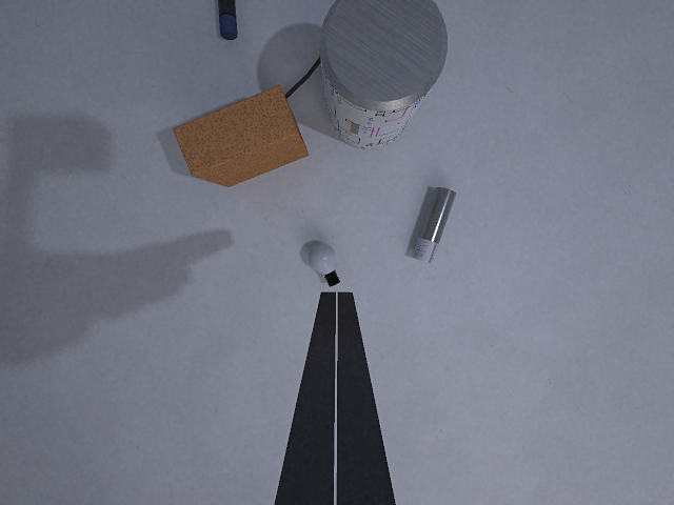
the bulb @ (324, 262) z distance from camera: 0.29 m
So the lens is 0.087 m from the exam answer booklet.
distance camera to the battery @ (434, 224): 0.292 m
